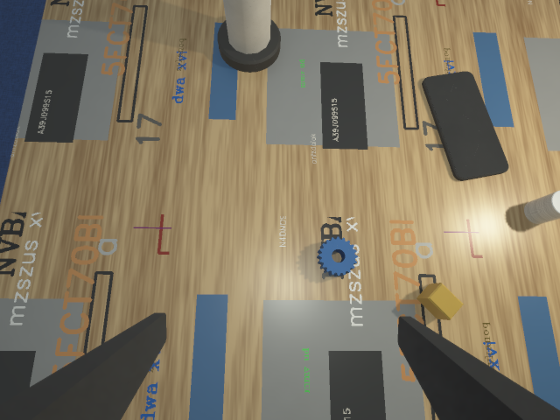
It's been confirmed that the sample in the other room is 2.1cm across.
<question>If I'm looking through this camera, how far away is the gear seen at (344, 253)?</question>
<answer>I'd say 40.9cm.</answer>
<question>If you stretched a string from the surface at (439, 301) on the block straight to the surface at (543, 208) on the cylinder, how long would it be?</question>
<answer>It comes to 18.2cm.</answer>
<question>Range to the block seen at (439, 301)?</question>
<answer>About 38.5cm from the camera.</answer>
